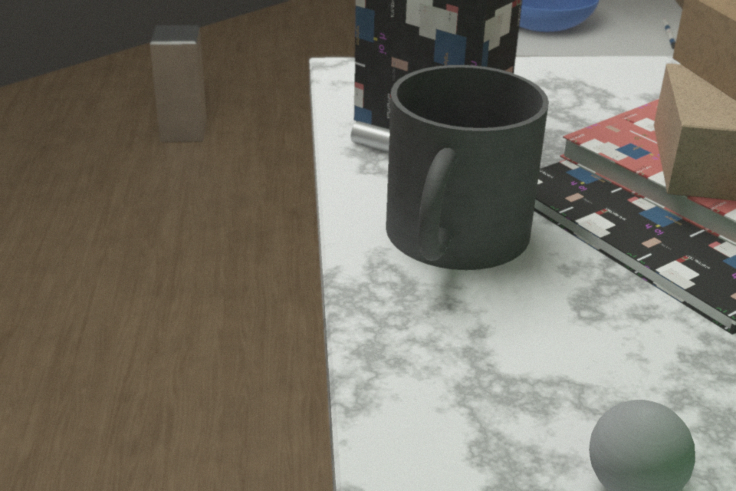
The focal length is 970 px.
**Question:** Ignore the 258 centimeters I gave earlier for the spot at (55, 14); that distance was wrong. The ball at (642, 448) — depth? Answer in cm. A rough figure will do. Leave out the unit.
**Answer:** 36

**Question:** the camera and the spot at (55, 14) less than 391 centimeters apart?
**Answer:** Yes

